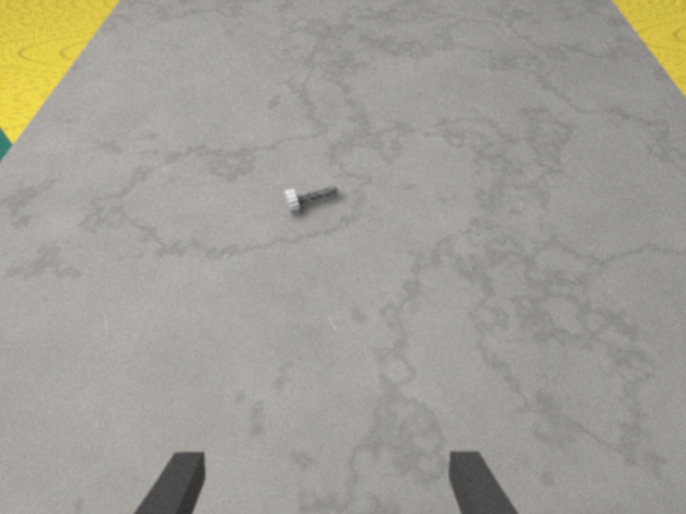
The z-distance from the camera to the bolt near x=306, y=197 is 0.355 metres.
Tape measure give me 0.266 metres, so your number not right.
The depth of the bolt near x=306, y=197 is 0.266 metres.
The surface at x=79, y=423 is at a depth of 0.197 metres.
